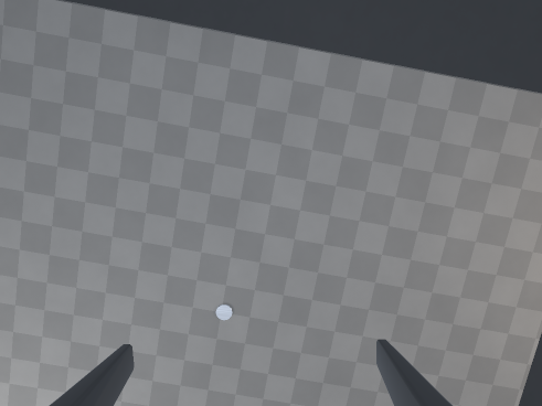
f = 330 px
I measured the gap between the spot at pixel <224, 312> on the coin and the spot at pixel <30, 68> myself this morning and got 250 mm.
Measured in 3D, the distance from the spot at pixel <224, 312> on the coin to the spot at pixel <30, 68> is 250 mm.
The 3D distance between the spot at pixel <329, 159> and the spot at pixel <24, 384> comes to 335 mm.
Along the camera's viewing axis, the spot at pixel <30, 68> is 261 mm out.
